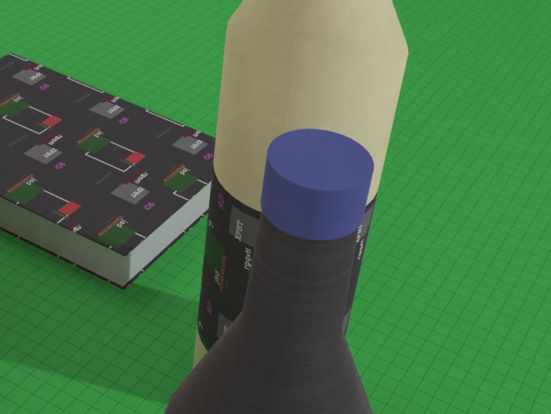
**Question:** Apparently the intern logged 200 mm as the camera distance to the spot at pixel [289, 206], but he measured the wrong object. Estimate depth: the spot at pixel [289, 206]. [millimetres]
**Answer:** approximately 274 mm

